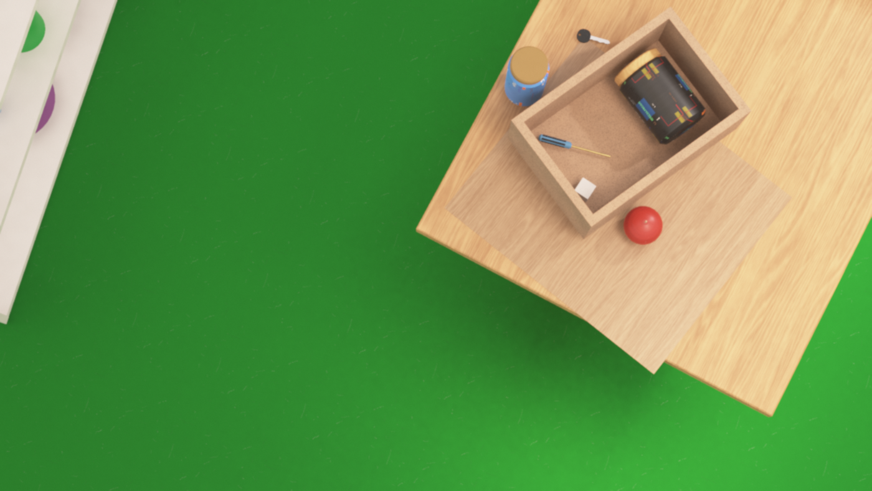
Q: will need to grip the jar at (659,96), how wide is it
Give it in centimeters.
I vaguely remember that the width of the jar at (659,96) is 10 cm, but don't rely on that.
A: roughly 9 cm
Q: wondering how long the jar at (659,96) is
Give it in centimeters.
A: roughly 13 cm
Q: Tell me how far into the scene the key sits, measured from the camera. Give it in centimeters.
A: roughly 250 cm
